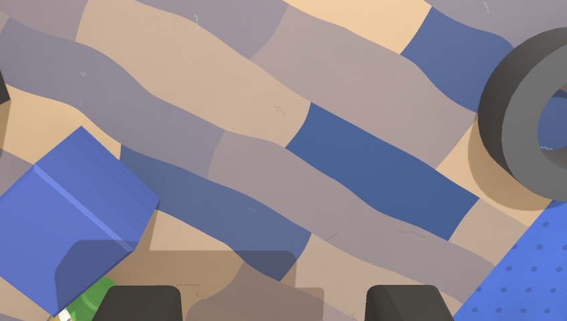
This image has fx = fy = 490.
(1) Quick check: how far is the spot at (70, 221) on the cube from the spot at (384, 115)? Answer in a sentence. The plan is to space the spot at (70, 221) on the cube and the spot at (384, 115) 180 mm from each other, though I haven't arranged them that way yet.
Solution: In the real scene, the spot at (70, 221) on the cube and the spot at (384, 115) are separated by 106 mm, point to point.
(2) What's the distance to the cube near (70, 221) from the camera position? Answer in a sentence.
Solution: In camera coordinates, the cube near (70, 221) has a depth of 140 mm.
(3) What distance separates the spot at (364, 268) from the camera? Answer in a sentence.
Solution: The camera is separated from the spot at (364, 268) by 191 mm.
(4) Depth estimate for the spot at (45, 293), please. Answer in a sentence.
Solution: The z-distance from the camera to the spot at (45, 293) is 148 mm.
